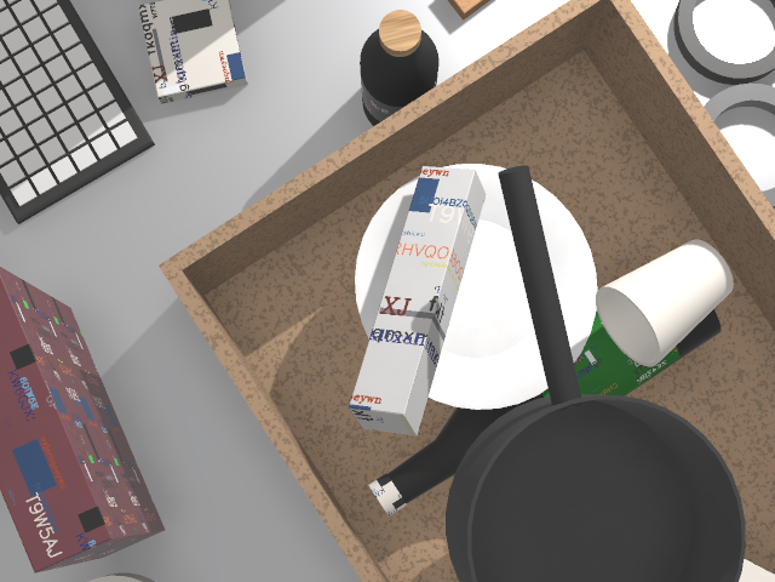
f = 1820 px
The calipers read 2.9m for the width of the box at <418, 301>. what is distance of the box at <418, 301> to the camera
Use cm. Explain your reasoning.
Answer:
2.9m can't be right, so I'll go by the picture.
Actual size ~ 5.1 cm
Opposite edges: (385, 290), (452, 309)
Apparent size = sqrt((452 - 385)**2 + (309 - 290)**2) = 70 px
Depth = focal length * actual size / apparent size = 1820 * 5.1 / 70 = 132.6 cm
